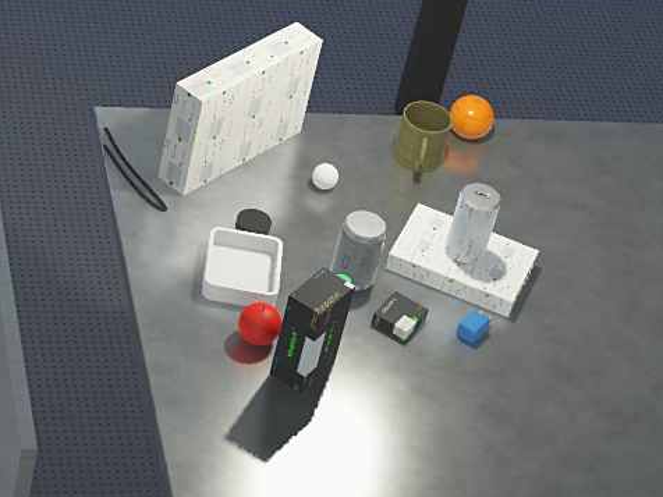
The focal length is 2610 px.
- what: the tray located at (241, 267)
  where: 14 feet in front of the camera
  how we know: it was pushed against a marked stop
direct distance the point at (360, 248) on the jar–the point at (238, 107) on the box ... 1 foot.
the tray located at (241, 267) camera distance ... 14 feet.
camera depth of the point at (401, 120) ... 15 feet.
